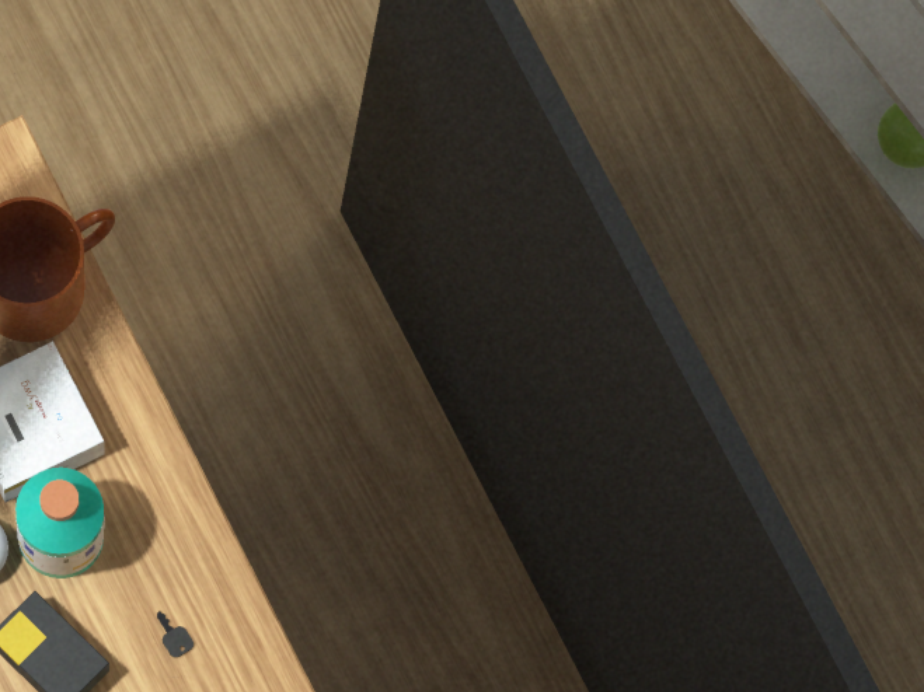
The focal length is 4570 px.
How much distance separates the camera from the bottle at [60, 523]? I'd estimate 3.54m.
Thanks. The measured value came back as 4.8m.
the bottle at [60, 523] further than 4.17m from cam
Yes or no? Yes
